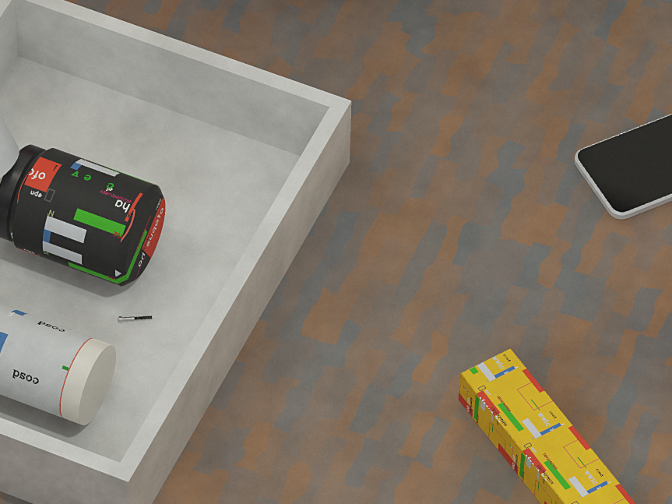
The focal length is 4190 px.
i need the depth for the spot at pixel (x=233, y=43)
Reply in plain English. 11.2 ft.
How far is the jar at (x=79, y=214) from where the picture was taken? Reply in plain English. I'd say 10.5 ft.
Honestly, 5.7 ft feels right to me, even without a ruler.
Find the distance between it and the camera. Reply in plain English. It's about 10.5 ft away.
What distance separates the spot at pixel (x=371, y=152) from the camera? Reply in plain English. Estimated at 10.9 ft.
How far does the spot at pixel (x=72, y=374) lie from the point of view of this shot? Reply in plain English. The camera is 10.2 ft from the spot at pixel (x=72, y=374).
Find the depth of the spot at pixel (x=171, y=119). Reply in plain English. The camera is 11 ft from the spot at pixel (x=171, y=119).
